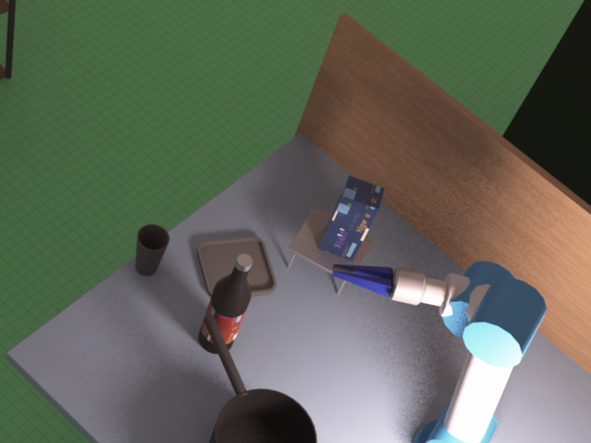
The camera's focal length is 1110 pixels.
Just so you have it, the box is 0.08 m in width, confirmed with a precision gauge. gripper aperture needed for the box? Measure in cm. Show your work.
Physical span = 8.0 cm (given)
No estimate is needed, so the answer is 8.0 cm.
